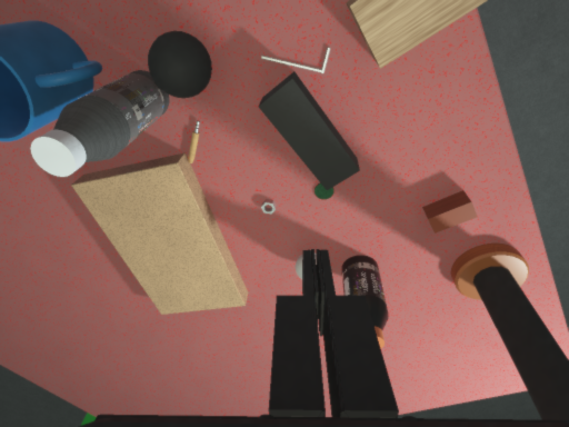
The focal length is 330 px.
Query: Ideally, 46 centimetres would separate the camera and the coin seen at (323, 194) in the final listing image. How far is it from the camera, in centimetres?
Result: 40.4 centimetres
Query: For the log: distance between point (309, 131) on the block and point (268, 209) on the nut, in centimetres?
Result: 12.8 centimetres
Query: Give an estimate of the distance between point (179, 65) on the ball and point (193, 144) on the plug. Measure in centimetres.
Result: 10.5 centimetres
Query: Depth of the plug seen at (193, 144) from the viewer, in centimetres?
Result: 37.4 centimetres
